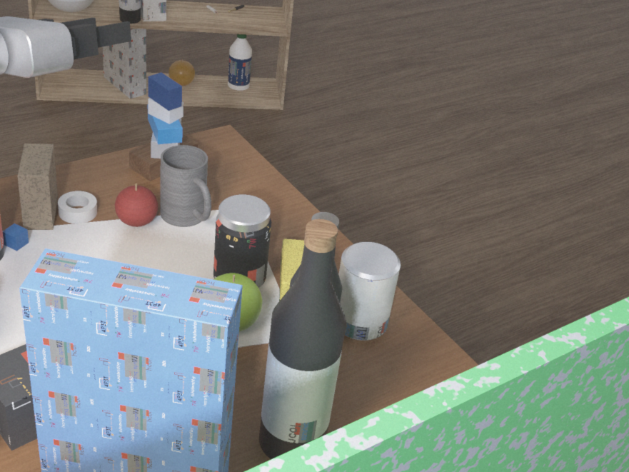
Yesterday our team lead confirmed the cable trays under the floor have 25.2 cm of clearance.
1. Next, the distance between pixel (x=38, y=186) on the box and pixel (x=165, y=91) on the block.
~23.8 cm
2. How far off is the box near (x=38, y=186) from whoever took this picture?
~124.1 cm
